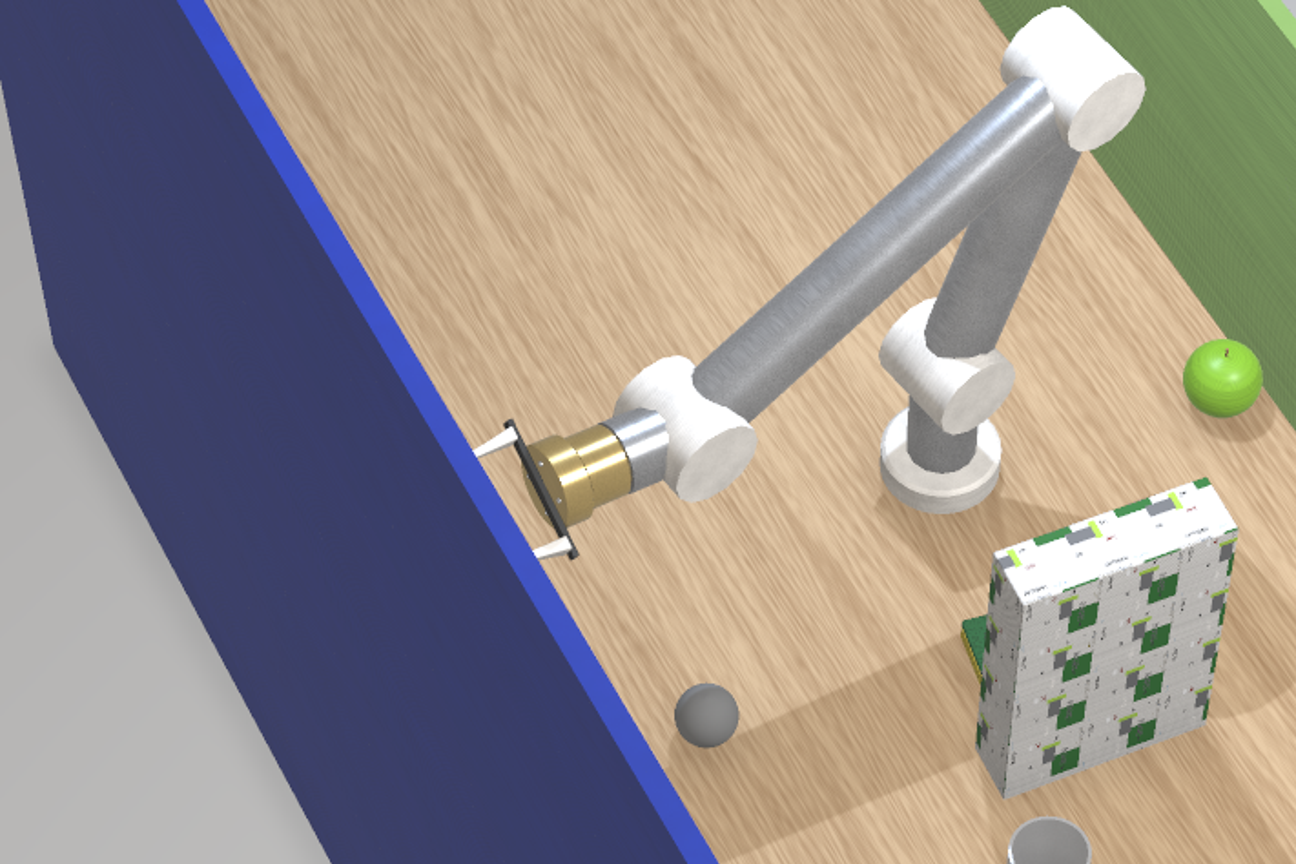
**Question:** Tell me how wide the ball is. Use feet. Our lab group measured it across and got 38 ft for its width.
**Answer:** That 38 ft doesn't fit this picture. I'd estimate 0.2 ft.

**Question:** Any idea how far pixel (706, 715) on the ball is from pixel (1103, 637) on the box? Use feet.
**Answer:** 1.2 ft

